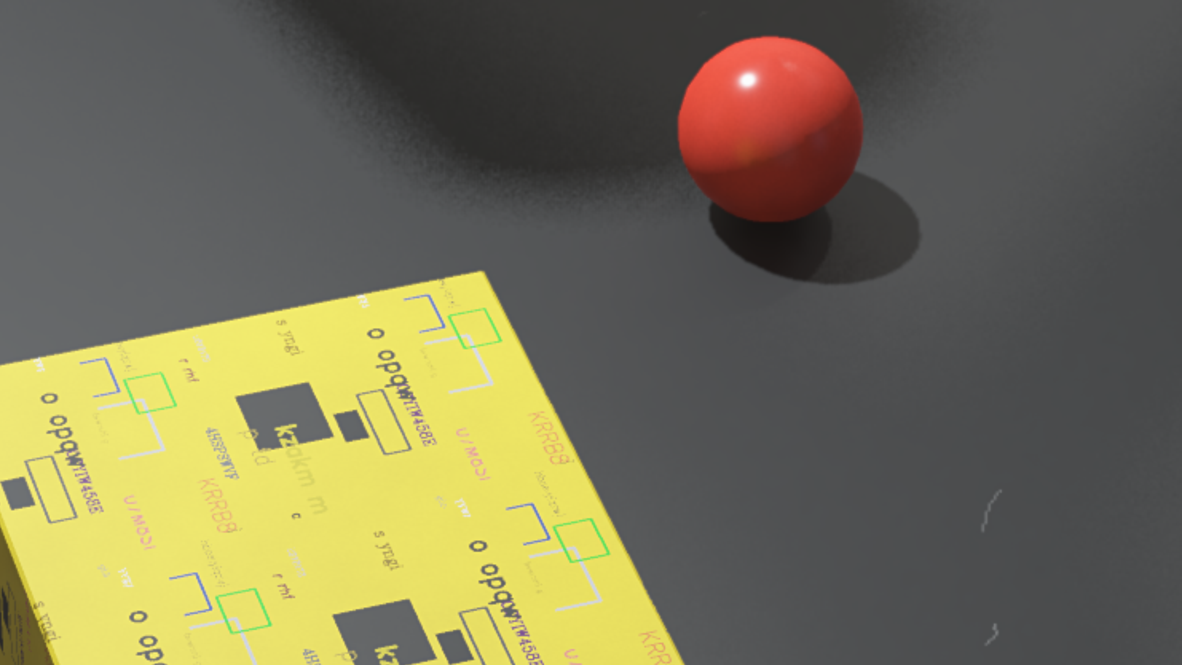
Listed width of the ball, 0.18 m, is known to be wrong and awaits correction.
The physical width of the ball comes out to 0.04 m.
